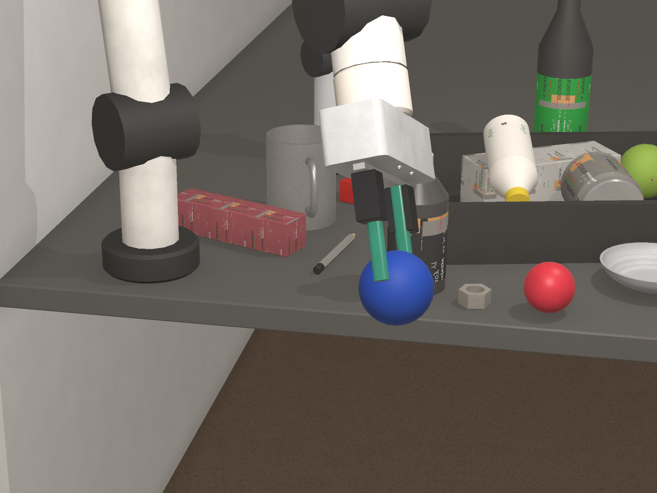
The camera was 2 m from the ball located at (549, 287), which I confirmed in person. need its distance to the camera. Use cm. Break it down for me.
Depth ≈ 200.0 cm, as given
No estimate is needed, so the answer is 200.0 cm.
